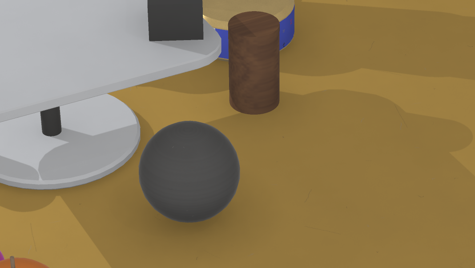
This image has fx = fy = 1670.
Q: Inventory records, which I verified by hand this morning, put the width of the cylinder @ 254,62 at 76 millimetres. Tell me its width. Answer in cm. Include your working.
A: Actual span ≈ 7.6 cm (as stated)
So the width is 7.6 cm.
